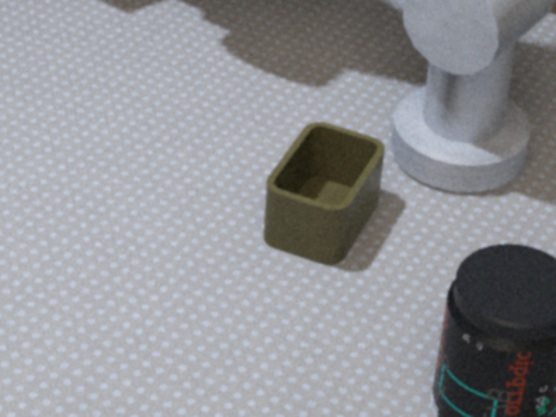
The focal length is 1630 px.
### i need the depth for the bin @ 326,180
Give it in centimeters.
129.9 centimeters

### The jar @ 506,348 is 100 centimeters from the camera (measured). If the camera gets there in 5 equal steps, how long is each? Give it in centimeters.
20 centimeters

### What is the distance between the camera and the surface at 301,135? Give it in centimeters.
122.9 centimeters

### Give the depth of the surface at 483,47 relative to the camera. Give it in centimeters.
117.8 centimeters

